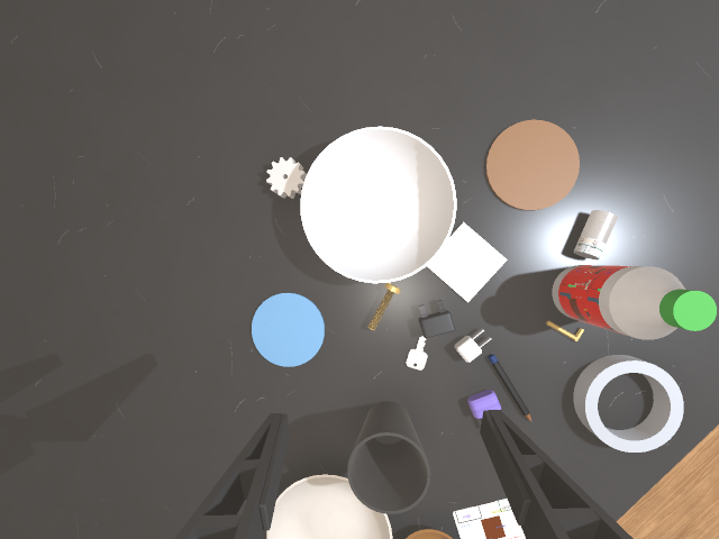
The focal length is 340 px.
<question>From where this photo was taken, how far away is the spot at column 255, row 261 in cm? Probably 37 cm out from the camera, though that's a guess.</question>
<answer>42.9 cm or so.</answer>
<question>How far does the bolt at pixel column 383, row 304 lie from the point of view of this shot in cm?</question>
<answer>That's 40.6 cm.</answer>
